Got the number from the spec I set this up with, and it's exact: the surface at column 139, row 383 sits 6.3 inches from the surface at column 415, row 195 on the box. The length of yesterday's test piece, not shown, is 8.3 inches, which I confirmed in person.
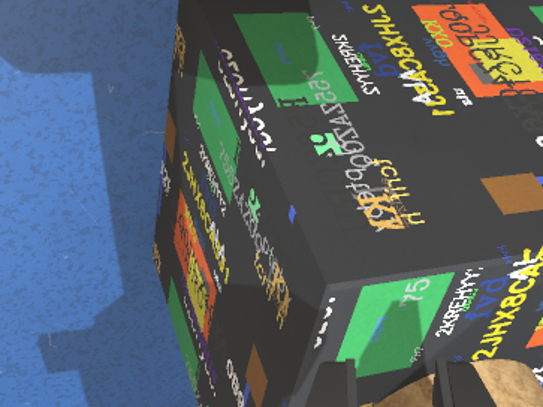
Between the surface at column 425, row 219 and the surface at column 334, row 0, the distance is 2.3 inches.
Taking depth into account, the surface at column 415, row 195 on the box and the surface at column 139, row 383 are 6.3 inches apart.
